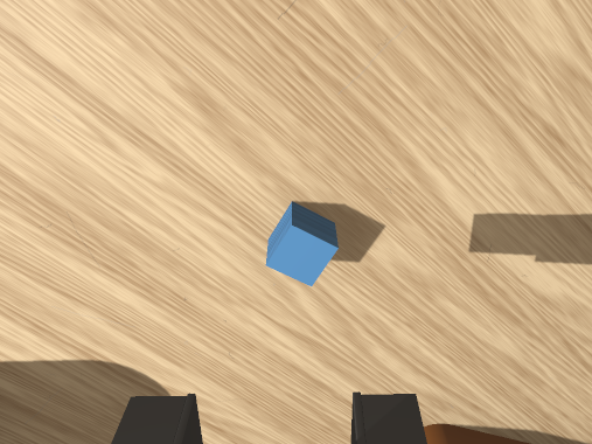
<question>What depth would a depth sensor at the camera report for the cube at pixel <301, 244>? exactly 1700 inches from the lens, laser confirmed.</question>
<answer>Roughly 7.8 inches. The 1700 inches figure must have the wrong number or unit.</answer>
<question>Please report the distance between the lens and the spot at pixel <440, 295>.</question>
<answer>Approx. 9.3 inches.</answer>
